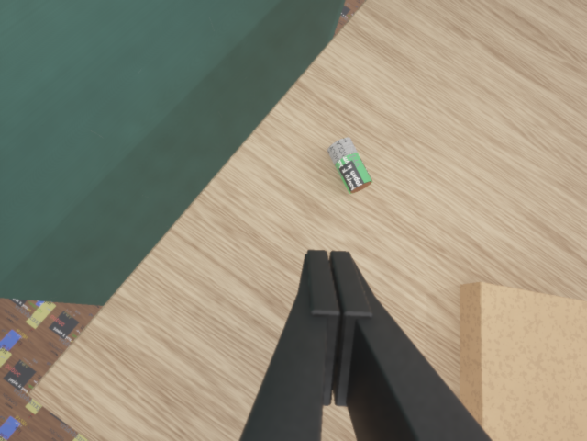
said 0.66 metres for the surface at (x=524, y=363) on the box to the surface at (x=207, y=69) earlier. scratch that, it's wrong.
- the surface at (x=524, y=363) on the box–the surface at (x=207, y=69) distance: 0.528 metres.
